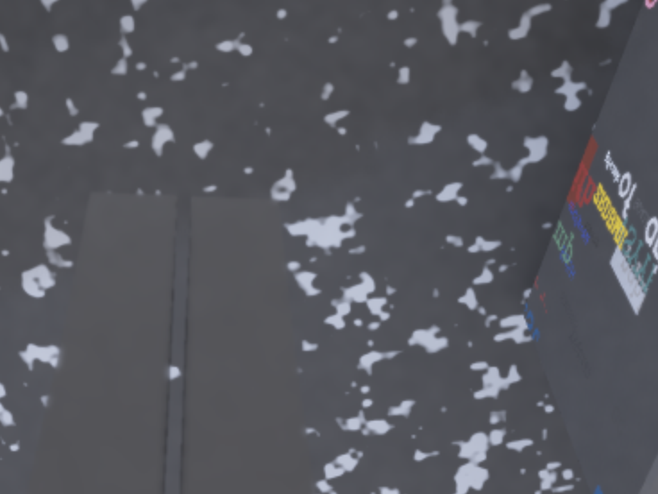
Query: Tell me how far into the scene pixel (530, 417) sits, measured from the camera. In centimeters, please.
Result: Estimated at 26.9 cm.
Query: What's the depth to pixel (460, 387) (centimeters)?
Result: 26.4 cm, roughly.
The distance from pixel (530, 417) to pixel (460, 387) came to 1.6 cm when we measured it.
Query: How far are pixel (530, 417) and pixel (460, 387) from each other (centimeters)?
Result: I get 1.6 cm.
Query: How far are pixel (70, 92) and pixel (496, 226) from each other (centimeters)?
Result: Straight line: 8 cm.
